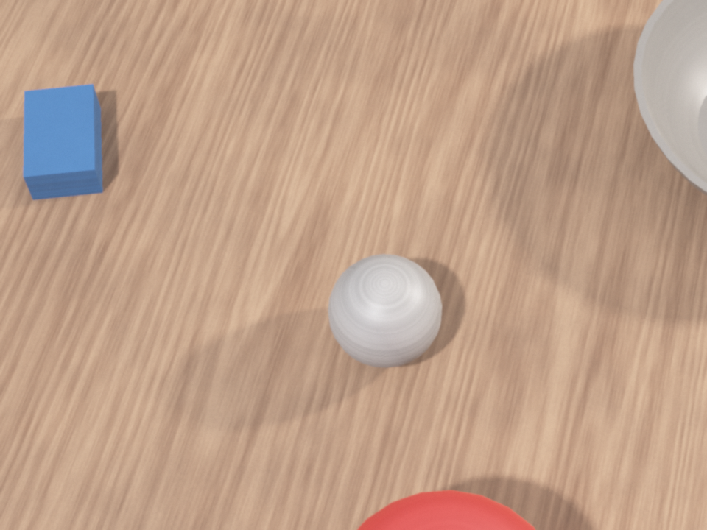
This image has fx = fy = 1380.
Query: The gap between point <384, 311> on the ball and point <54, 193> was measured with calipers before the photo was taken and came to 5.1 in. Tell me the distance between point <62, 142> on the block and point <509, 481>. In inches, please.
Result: around 7.2 in
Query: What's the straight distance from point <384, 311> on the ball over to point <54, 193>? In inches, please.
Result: 5.1 in
